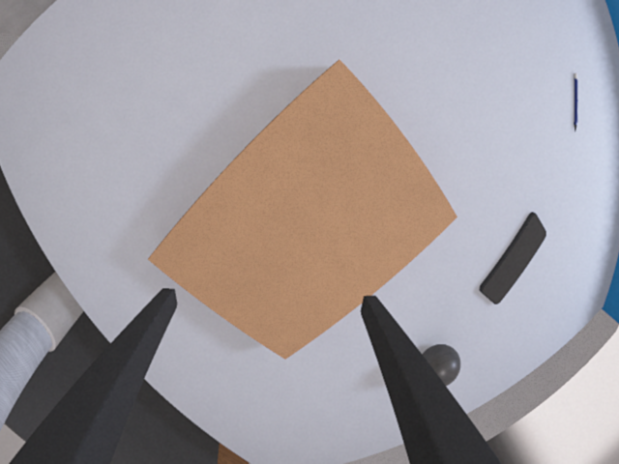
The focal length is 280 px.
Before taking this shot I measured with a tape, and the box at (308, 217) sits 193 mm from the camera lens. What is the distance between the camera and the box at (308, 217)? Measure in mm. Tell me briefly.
Depth: 193 millimeters.
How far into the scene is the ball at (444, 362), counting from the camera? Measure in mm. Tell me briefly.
267 millimeters from the camera.
